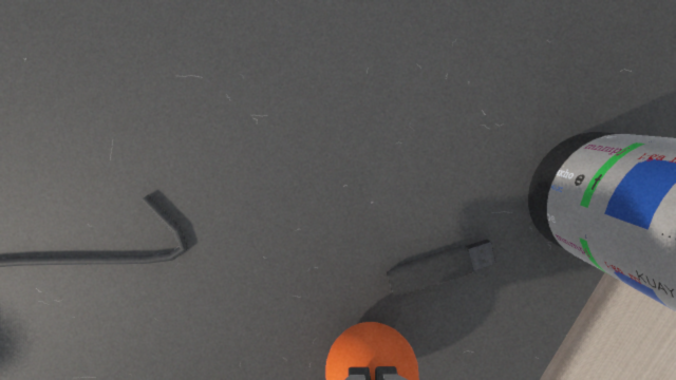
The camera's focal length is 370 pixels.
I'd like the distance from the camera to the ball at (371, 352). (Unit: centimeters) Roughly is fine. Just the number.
16
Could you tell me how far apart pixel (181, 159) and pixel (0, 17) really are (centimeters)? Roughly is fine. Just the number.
9
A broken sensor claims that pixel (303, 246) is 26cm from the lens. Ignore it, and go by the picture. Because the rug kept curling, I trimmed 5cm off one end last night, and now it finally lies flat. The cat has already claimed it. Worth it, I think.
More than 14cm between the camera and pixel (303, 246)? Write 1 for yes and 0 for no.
1
